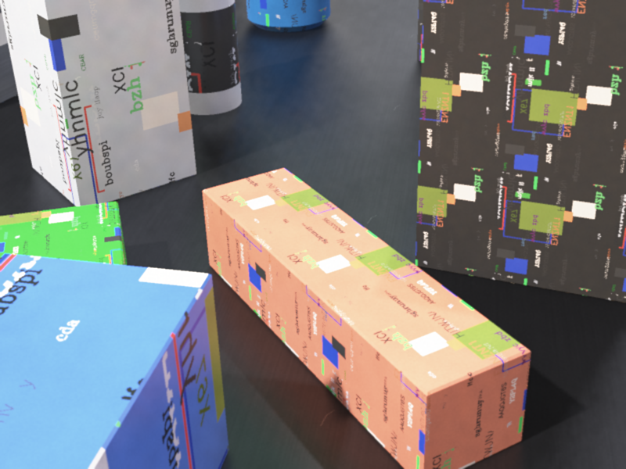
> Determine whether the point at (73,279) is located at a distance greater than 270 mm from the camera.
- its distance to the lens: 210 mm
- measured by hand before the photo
no
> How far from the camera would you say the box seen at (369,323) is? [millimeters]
It's 234 mm away.
